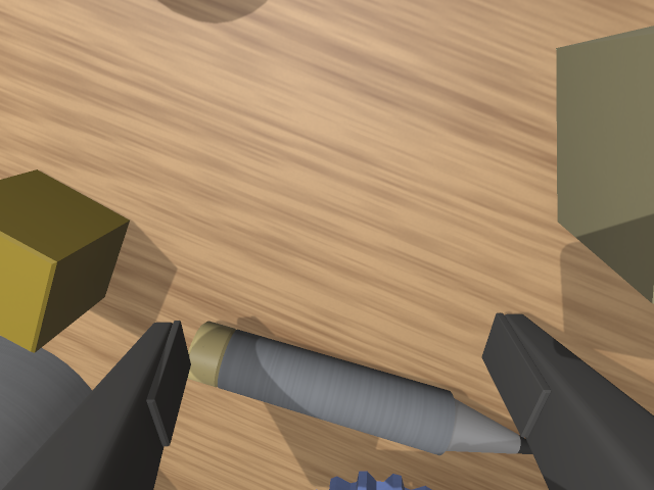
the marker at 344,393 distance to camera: 11.8 centimetres
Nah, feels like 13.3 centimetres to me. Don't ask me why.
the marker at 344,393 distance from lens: 11.8 centimetres
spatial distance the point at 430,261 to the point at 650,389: 7.3 centimetres
